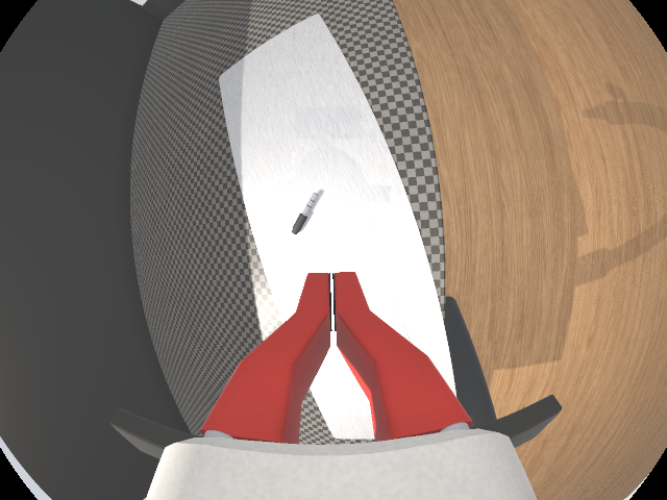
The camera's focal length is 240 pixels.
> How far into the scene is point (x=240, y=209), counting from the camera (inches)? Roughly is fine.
13
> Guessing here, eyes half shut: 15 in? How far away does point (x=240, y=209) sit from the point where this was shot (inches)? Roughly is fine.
13
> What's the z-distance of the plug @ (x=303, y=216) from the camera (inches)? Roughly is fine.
11
